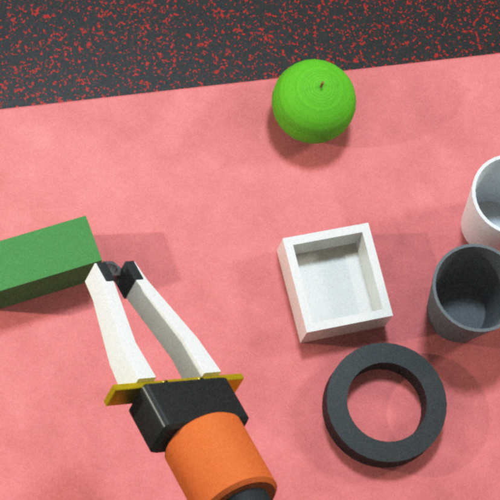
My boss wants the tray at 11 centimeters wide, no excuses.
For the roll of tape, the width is 12 centimeters.
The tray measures 9 centimeters across.
